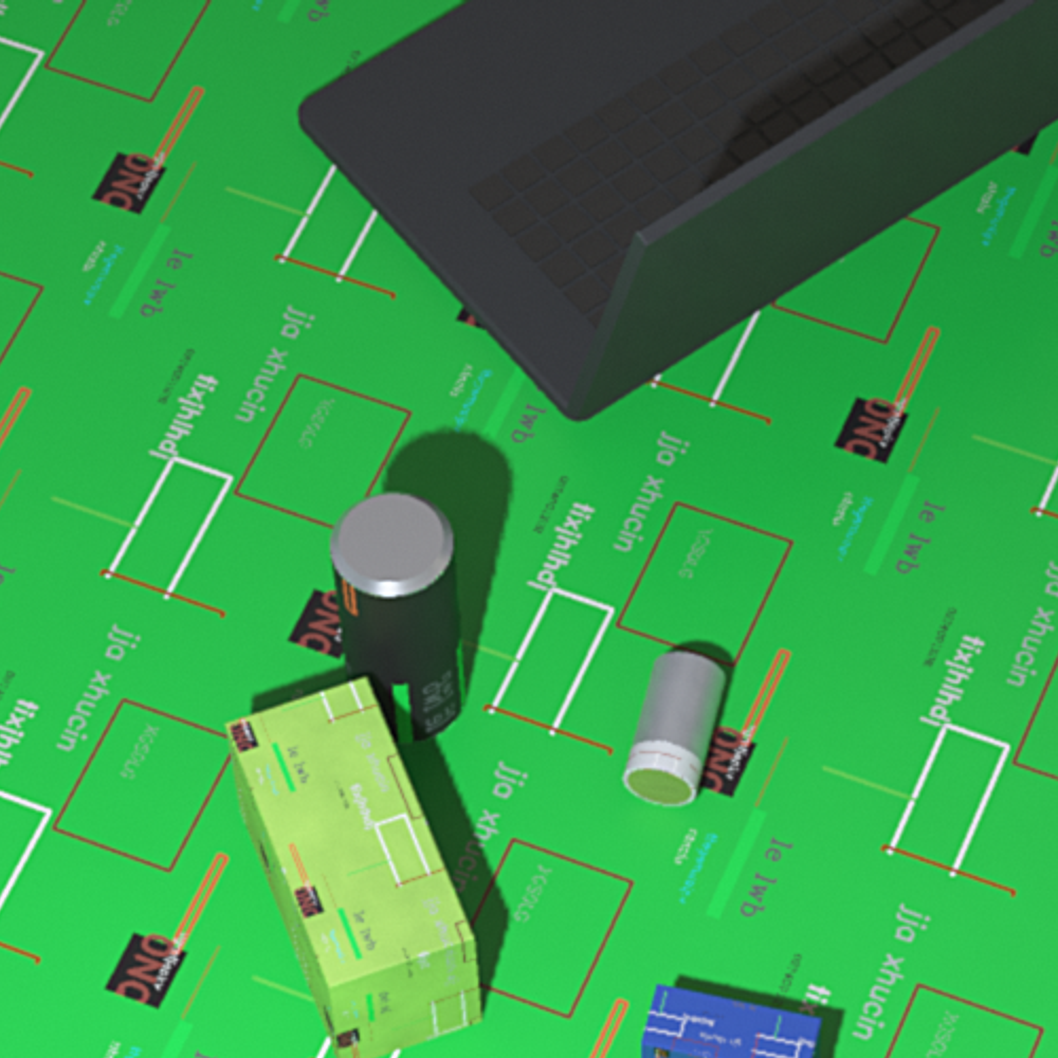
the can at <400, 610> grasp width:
0.05 m
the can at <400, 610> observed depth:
1.99 m
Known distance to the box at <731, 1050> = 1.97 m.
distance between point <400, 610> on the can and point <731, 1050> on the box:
0.24 m
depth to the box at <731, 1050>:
1.97 m
